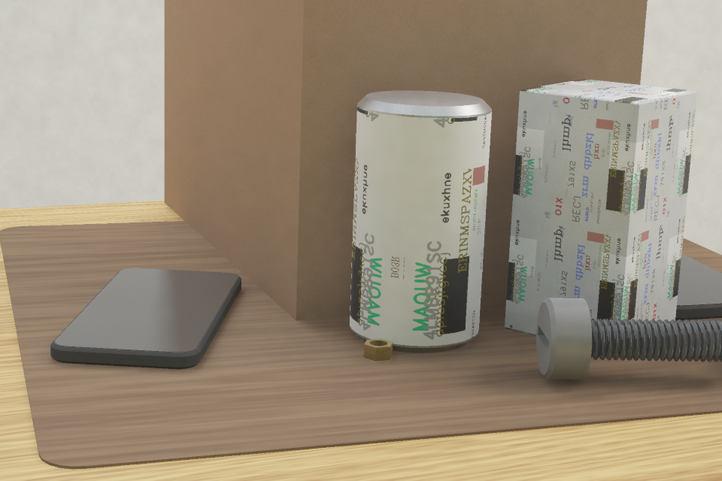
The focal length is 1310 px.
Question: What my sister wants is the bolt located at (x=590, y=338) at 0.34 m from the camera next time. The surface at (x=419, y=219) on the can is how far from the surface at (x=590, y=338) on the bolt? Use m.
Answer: They're about 0.098 m apart.

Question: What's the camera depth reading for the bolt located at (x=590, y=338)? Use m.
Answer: Somewhere near 0.594 m.

